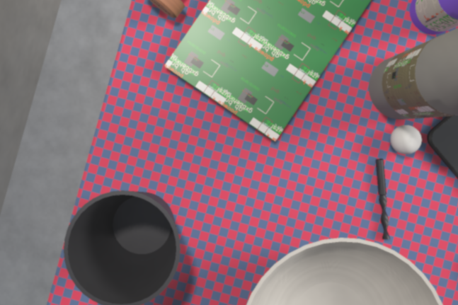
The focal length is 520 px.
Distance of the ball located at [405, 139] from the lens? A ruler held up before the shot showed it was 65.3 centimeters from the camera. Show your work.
Distance = 65.3 cm (given)
No estimate is needed, so the answer is 65.3 cm.
